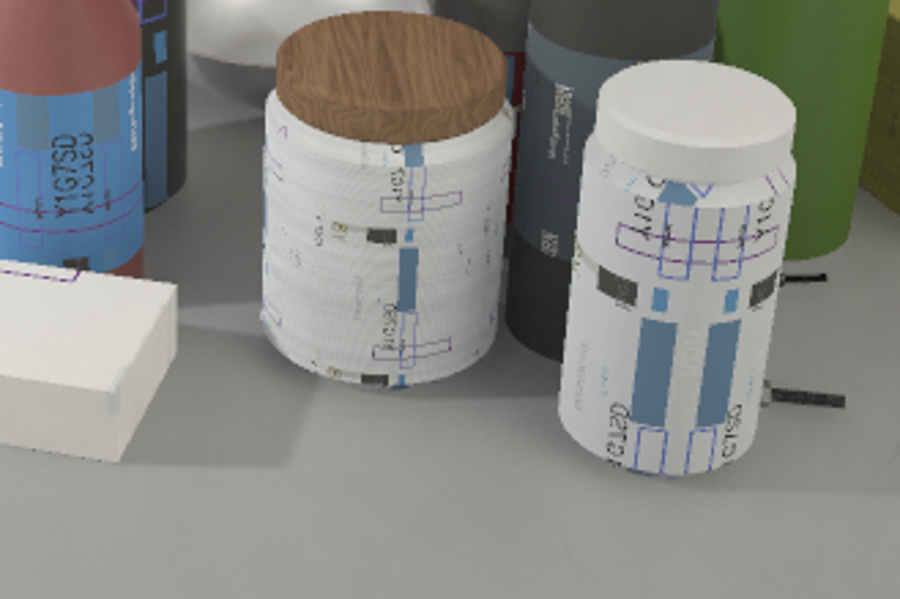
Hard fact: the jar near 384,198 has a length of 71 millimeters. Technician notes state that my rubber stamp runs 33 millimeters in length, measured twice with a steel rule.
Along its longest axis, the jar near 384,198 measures 71 millimeters.
